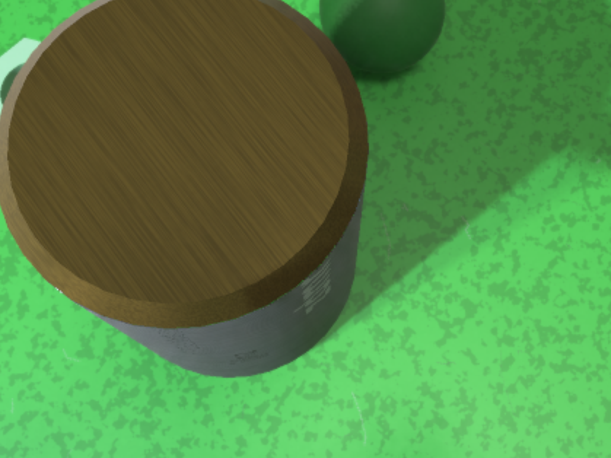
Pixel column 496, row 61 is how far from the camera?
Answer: Approx. 11.8 inches
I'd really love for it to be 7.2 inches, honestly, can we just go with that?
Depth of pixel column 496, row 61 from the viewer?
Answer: Approx. 11.8 inches
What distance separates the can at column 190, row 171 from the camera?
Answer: Approx. 7 inches
